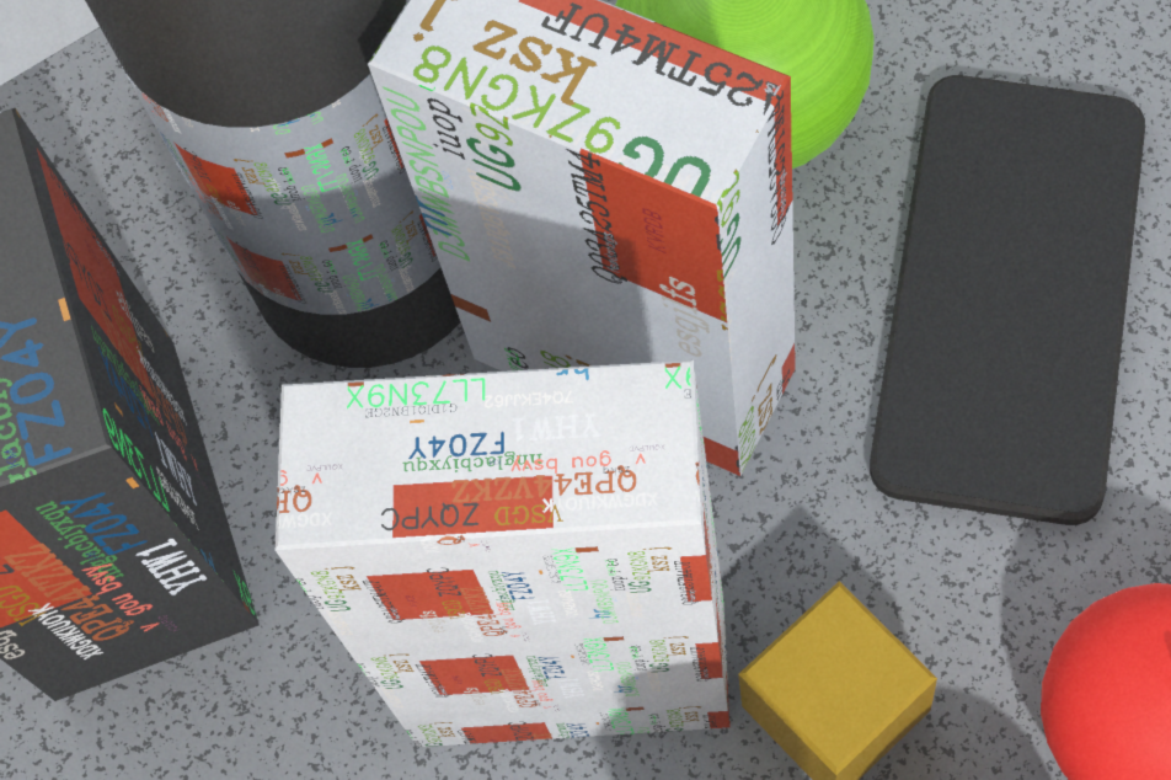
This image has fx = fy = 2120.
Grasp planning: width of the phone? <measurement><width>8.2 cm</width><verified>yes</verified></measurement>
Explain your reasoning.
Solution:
Physical size ~ 8.2 cm, as given
No estimate is needed, so the answer is 8.2 cm.
